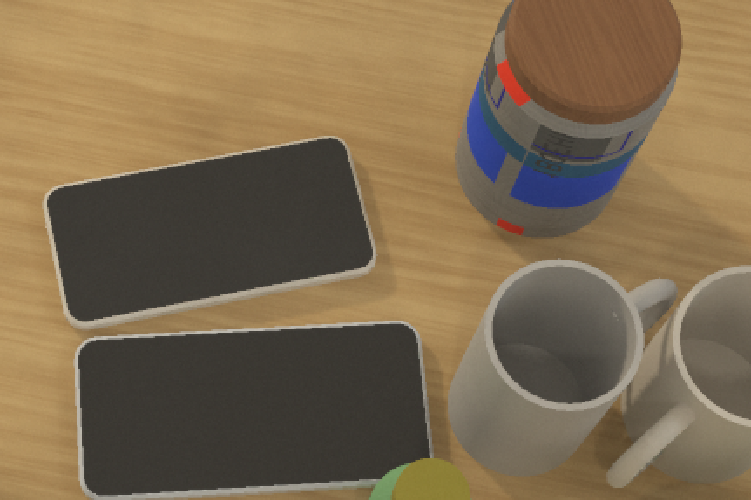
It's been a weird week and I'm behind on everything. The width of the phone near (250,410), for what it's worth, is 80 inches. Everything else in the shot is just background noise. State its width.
I think there's been a mix-up: it looks like 3 inches, not 80 inches.

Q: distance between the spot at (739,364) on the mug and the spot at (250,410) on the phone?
9.1 inches

